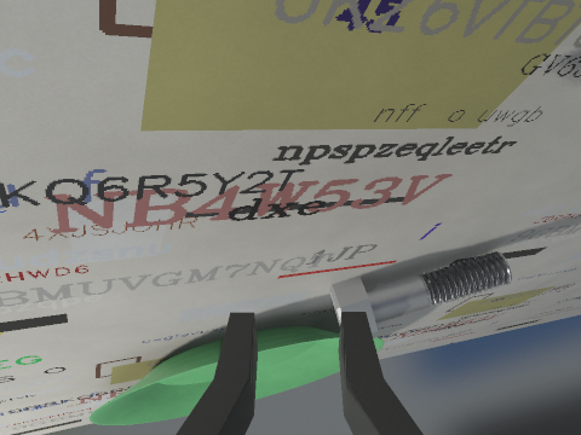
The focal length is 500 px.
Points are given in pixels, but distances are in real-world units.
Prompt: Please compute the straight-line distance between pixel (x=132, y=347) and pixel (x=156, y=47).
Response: 0.223 meters.

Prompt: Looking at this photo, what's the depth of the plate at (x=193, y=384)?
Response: 0.413 meters.

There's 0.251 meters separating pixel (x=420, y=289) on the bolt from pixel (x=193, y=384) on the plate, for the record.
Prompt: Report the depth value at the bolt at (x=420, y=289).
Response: 0.292 meters.

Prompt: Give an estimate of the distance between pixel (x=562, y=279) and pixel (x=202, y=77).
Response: 0.476 meters.

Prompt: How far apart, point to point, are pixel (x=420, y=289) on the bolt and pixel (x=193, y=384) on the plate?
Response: 0.251 meters.

